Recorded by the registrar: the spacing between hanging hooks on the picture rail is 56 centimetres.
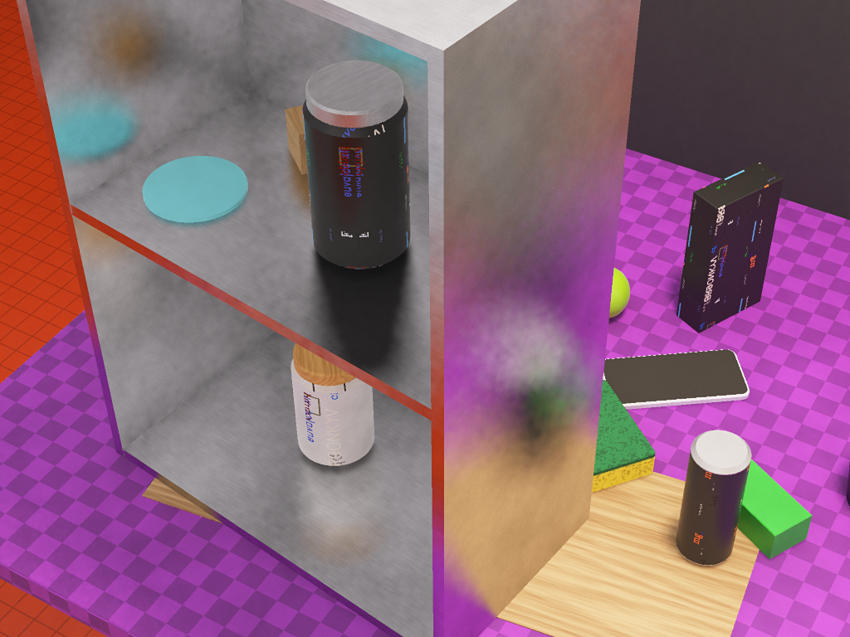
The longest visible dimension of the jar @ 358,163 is 16.5 centimetres.
